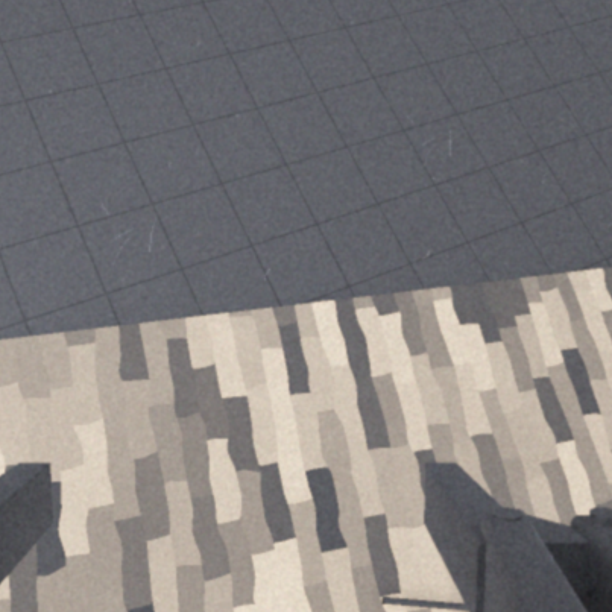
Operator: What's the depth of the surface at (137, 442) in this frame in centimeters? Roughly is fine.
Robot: 28
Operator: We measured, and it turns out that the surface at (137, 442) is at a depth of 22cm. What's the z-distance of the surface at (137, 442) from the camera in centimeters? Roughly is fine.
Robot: 22
